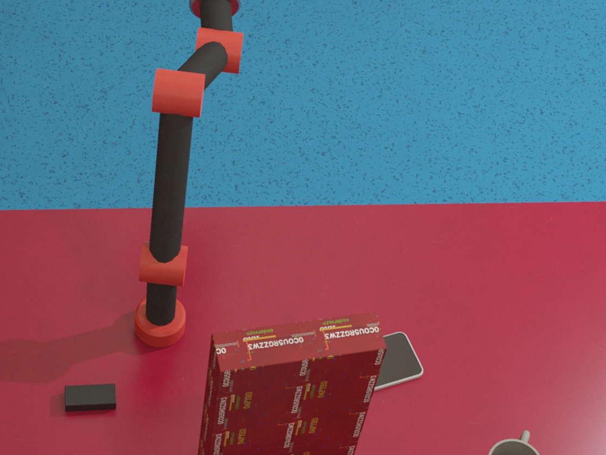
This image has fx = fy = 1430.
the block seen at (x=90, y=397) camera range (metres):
1.88
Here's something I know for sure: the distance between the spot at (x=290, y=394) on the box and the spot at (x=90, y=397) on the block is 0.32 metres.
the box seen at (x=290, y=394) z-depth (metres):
1.62
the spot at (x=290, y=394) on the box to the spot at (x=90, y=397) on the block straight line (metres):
0.32
